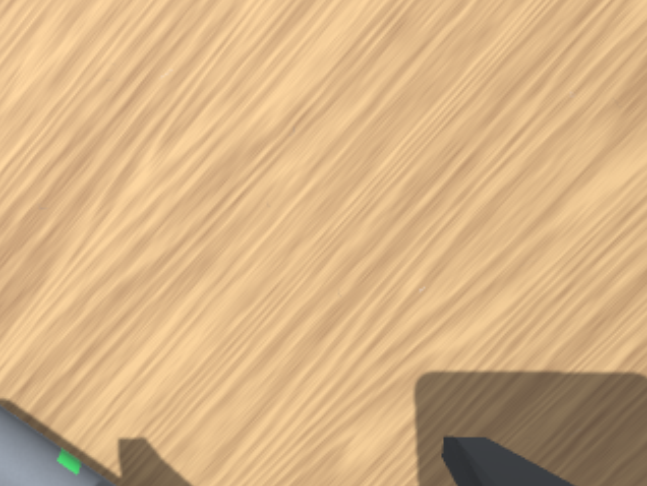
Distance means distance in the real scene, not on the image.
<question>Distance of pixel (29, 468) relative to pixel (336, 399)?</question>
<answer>8.6 centimetres.</answer>
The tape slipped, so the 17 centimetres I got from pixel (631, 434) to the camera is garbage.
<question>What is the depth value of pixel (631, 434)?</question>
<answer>24.5 centimetres.</answer>
